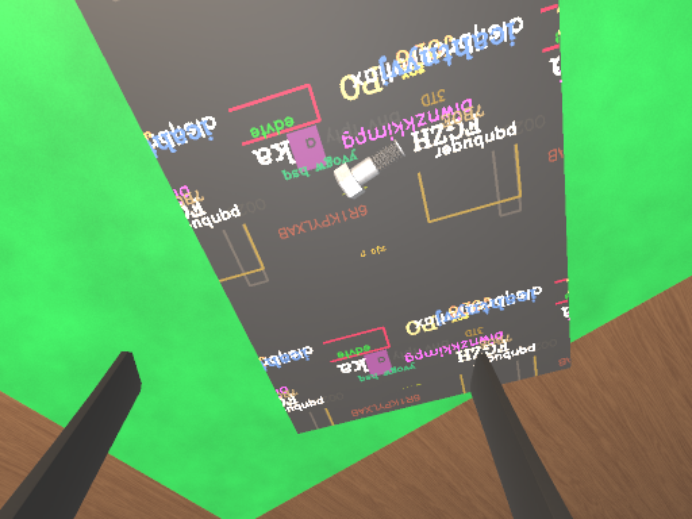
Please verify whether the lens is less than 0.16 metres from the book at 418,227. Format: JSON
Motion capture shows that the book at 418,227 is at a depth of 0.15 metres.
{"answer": true}

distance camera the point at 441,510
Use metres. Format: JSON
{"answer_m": 1.214}

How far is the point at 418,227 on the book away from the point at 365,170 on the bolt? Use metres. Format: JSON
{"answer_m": 0.032}

